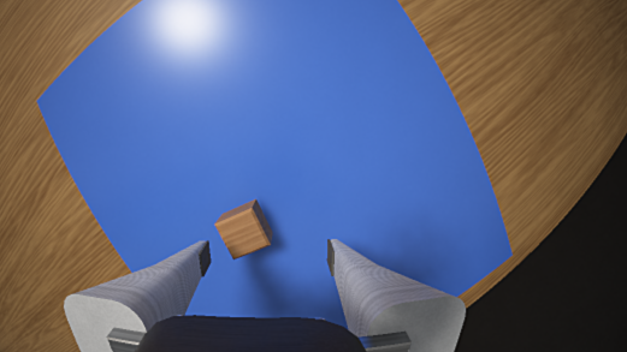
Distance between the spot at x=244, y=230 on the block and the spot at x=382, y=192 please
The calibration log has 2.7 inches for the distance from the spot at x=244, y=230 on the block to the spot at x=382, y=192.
2.7 inches
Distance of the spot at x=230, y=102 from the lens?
5.3 inches
